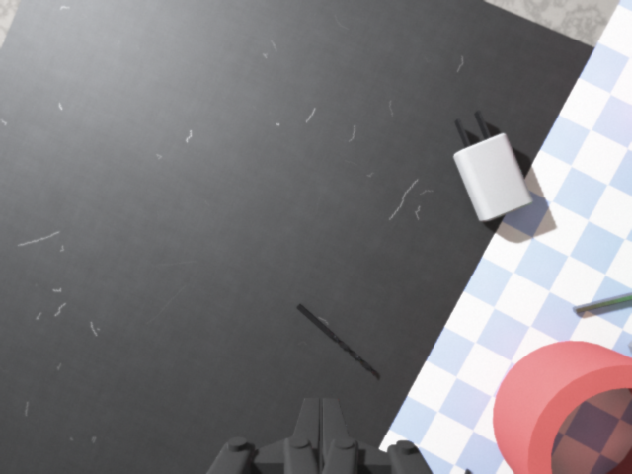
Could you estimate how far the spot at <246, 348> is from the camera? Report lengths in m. 0.266
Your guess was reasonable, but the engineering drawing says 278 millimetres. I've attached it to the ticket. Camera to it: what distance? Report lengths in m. 0.278
